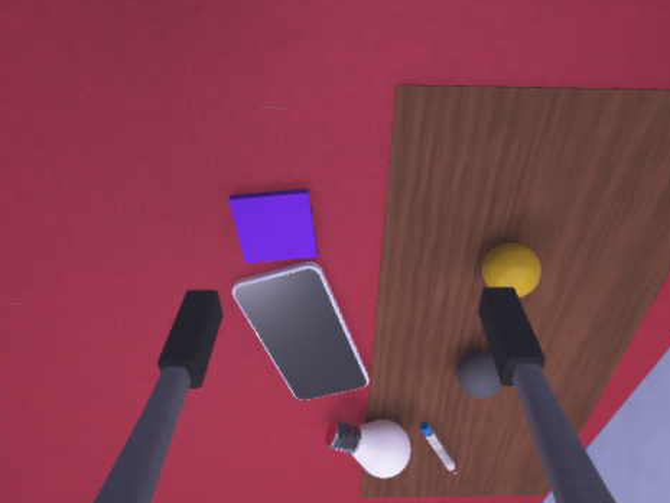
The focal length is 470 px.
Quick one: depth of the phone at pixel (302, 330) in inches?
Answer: about 15.4 in
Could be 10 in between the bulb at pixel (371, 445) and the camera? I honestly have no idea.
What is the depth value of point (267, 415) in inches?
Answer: about 18.6 in
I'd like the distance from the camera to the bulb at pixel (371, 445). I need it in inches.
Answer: about 17.2 in
